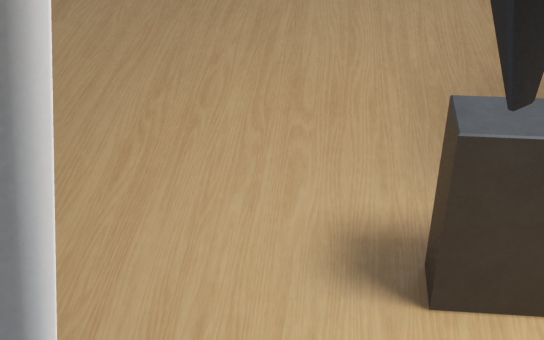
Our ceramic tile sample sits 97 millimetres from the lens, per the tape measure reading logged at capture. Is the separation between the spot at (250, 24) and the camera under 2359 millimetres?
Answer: No.
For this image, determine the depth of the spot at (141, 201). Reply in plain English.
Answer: Looks like 2163 millimetres.
